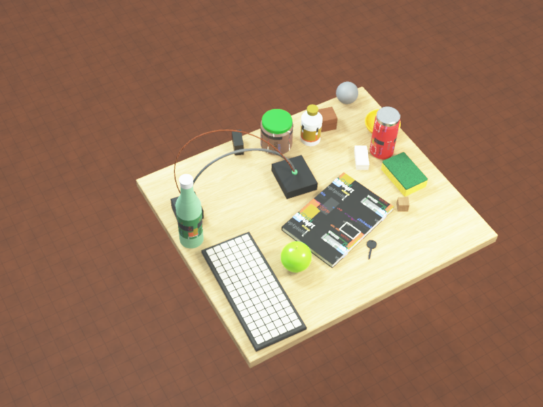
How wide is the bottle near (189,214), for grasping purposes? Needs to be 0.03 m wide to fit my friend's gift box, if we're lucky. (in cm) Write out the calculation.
Distance from the camera: about 194.0 cm
Edges: (176, 212), (201, 210)
Size in the image = sqrt((201 - 176)^2 + (212 - 210)^2) = 25 px
Focal length: about 830 px
Real size = distance from the camera * size in the image / focal length = 194.0 * 25 / 830 = 5.8 cm
